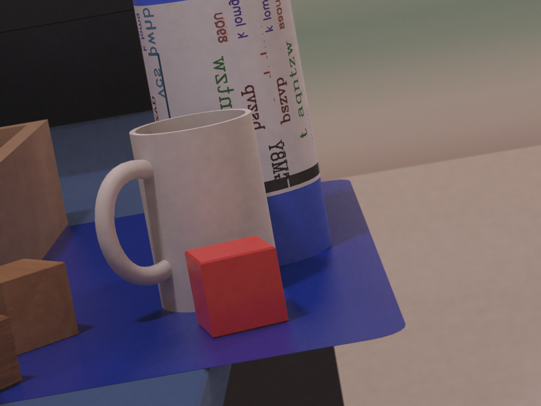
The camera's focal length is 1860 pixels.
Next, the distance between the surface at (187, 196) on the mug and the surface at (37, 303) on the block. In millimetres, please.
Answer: 94 mm
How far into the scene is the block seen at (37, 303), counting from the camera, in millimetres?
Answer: 946 mm
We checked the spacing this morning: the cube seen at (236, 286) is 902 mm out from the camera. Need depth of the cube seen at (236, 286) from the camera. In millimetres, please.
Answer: 902 mm
